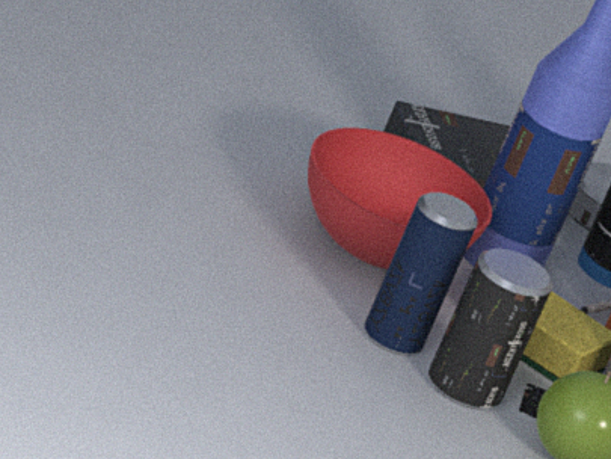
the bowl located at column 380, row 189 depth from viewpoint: 4.84 meters
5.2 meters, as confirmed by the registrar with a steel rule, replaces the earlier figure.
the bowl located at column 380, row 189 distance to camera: 5.2 meters
